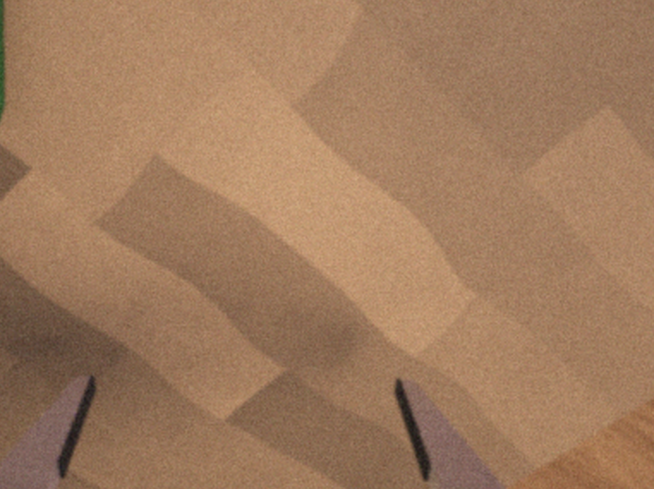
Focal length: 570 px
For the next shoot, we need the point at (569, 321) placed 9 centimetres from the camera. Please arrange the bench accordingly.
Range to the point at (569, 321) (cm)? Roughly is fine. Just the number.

20

